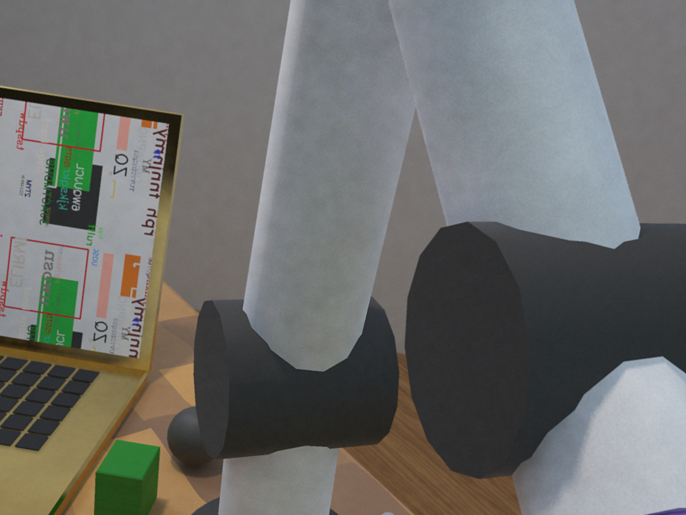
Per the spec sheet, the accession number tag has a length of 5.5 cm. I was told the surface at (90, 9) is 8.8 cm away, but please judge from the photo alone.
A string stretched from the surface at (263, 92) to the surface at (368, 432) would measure 233.3 cm.
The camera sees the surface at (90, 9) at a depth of 272 cm.
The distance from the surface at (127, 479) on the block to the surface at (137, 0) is 239 cm.
